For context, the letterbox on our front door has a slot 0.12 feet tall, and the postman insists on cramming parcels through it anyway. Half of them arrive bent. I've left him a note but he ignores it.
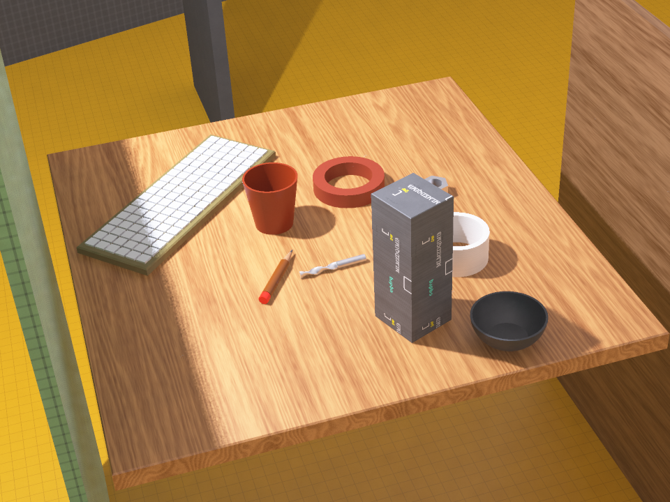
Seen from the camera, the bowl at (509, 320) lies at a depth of 5 feet.
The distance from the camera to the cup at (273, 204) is 5.5 feet.
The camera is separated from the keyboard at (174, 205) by 5.8 feet.
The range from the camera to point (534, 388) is 8.4 feet.
